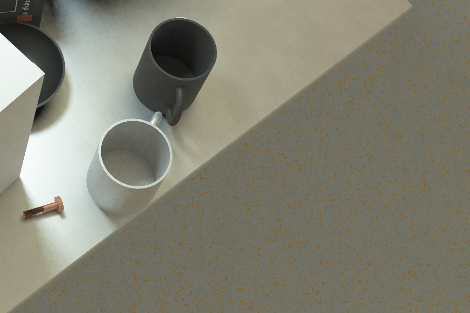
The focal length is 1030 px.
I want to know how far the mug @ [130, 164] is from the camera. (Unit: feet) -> 4.4
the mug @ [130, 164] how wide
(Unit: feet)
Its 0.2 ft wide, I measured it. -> 0.2
